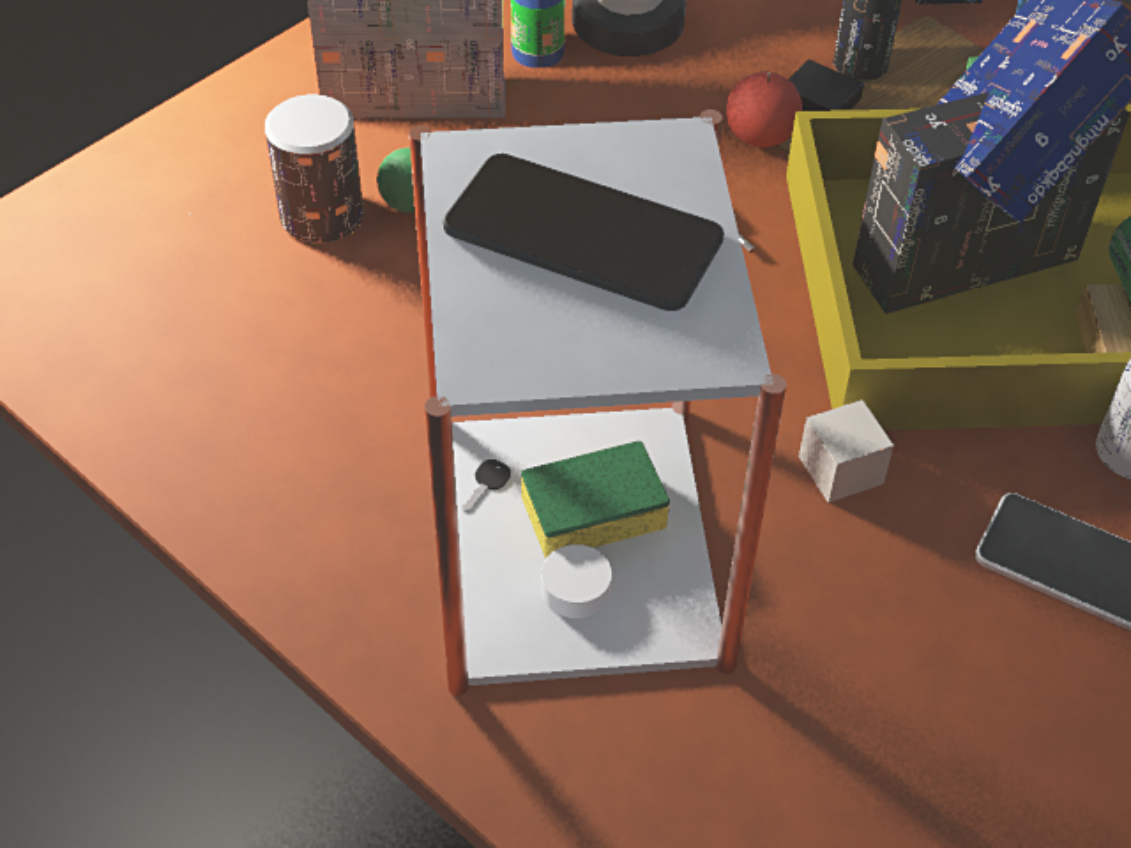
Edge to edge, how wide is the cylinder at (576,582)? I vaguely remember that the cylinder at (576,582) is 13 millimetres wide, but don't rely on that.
49 millimetres

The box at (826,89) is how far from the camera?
It's 1547 millimetres away.

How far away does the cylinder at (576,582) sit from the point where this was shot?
The cylinder at (576,582) sits about 1182 millimetres away.

